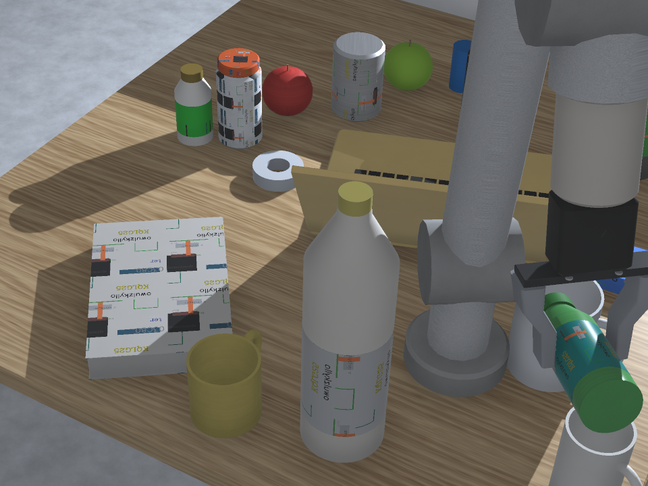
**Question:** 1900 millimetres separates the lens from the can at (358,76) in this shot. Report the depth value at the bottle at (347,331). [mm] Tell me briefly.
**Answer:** The depth of the bottle at (347,331) is 1219 millimetres.

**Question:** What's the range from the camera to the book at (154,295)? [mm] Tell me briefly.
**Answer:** The range from the camera to the book at (154,295) is 1535 millimetres.

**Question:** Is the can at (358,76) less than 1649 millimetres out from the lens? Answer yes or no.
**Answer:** no

